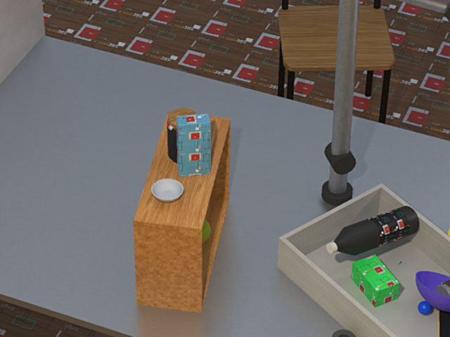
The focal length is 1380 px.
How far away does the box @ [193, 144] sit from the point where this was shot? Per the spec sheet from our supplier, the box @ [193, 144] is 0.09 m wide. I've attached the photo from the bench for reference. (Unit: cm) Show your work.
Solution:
Actual size = 9.0 cm (as stated)
Edges: (177, 145), (210, 144)
Size in pixels = √((210 − 177)² + (145 − 144)²) = 33 px
Distance = focal length × actual size / size in pixels = 1380 × 9.0 / 33 = 376.4 cm
